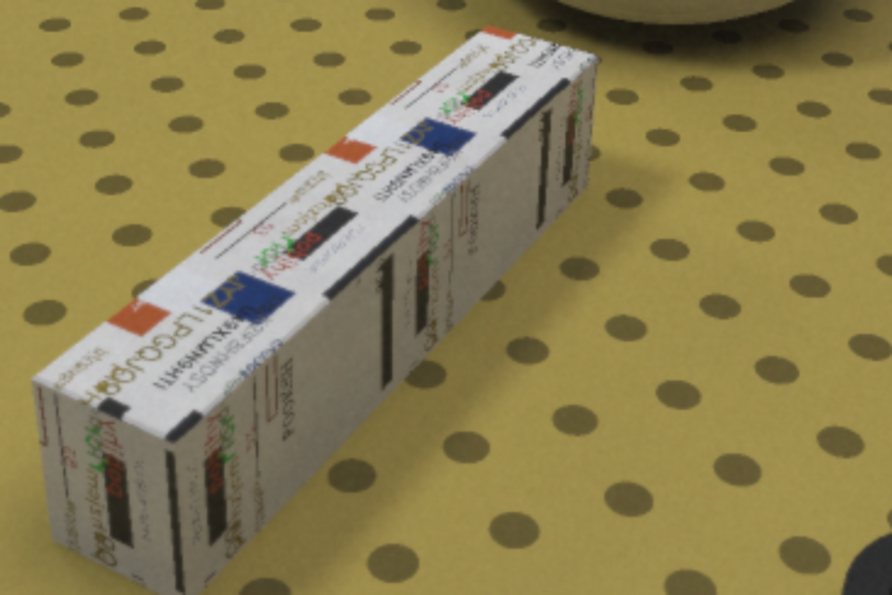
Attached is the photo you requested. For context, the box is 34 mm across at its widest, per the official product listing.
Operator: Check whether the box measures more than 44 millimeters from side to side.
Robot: no
